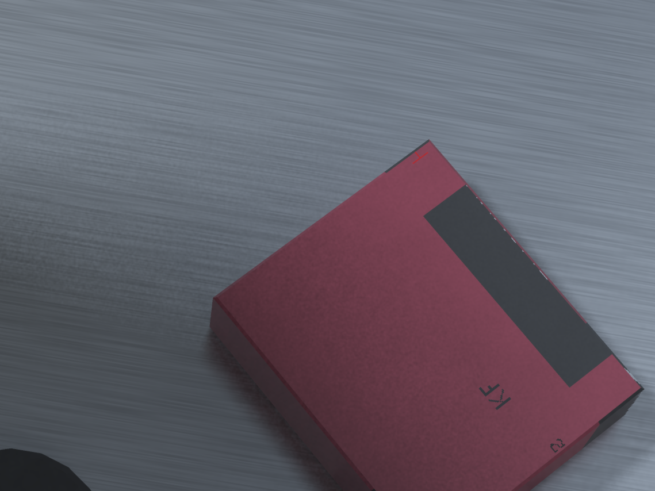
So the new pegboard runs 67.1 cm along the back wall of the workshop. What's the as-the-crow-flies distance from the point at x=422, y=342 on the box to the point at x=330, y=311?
2.5 cm
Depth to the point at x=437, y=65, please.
66.6 cm
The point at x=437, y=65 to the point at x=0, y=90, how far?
12.3 cm
